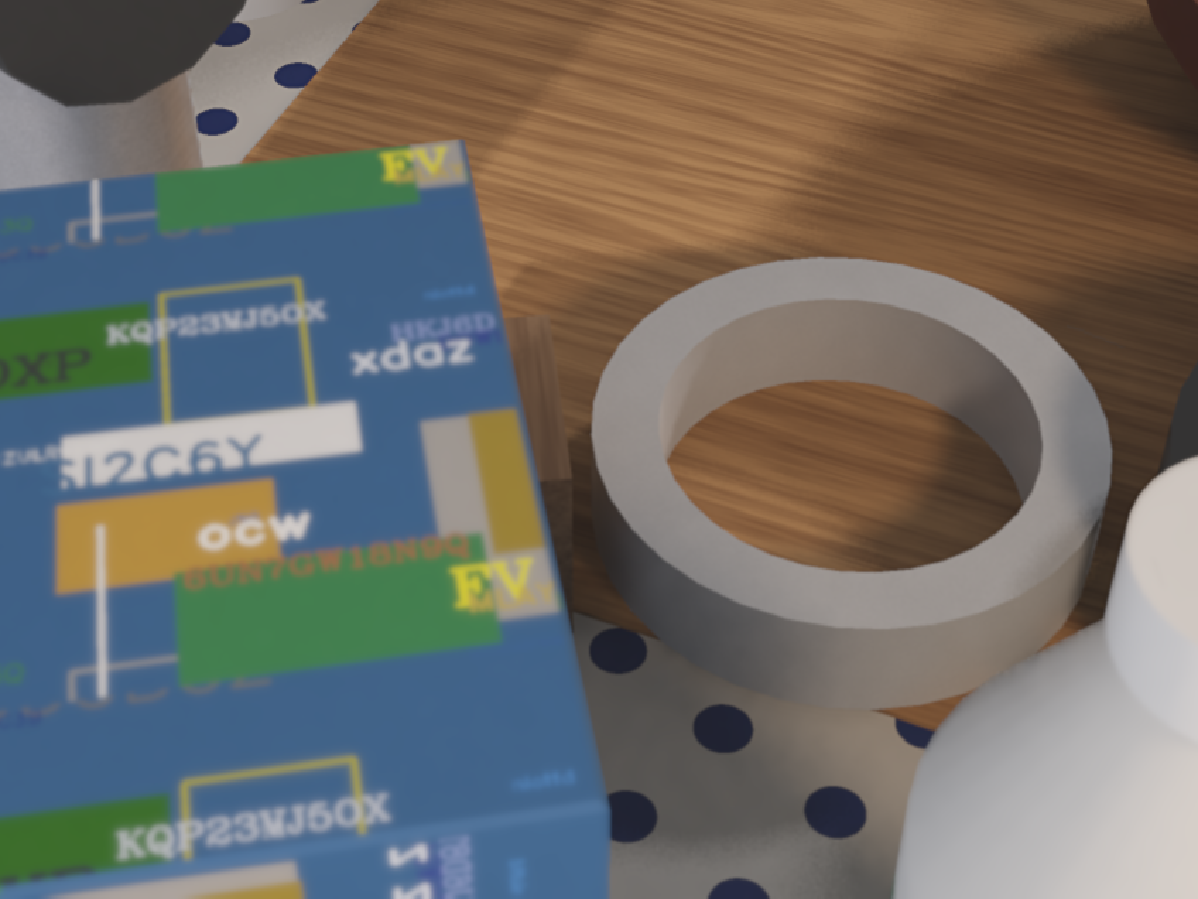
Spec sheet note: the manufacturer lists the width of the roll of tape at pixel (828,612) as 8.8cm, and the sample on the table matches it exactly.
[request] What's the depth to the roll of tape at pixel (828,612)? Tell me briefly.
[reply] The roll of tape at pixel (828,612) has a depth from the camera of 34.6cm.
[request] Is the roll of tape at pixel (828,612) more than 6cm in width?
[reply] yep
